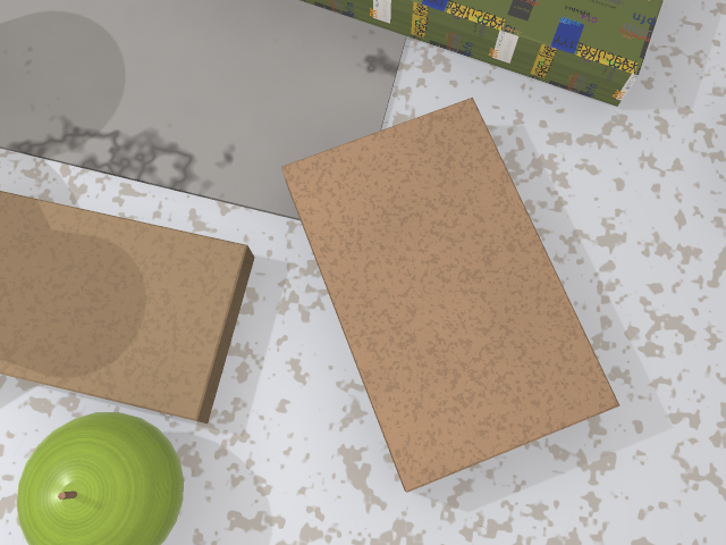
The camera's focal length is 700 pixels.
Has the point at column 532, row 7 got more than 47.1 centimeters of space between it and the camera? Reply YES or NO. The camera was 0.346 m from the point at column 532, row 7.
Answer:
NO
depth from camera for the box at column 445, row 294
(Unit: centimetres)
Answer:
31.4
